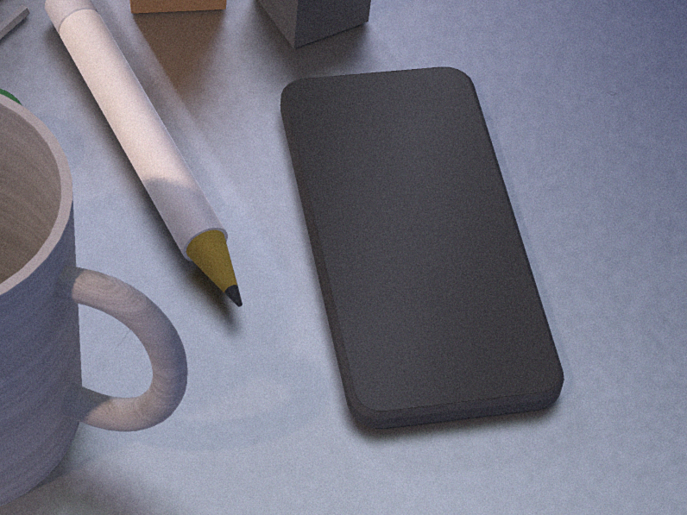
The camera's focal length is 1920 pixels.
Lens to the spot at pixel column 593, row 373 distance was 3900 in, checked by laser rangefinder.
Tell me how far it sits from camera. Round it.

It looks closer to 24 in, so I'd double-check that 3900 in.

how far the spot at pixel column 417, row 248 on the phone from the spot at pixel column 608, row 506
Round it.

approximately 4 in

